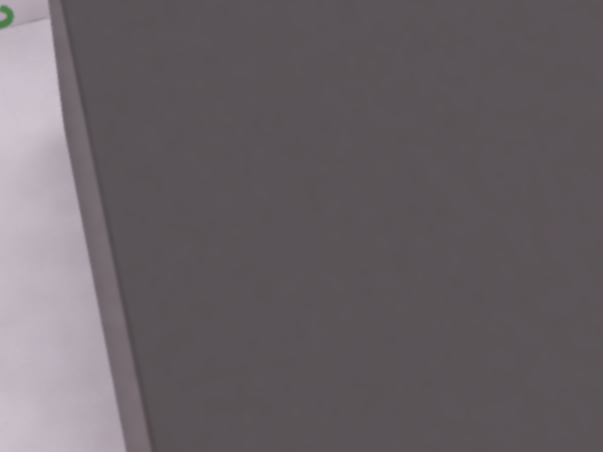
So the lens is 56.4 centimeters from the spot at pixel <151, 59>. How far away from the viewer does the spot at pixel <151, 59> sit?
That's 56.4 centimeters.

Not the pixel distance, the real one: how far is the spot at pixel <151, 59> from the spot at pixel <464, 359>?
I get 10.3 centimeters.

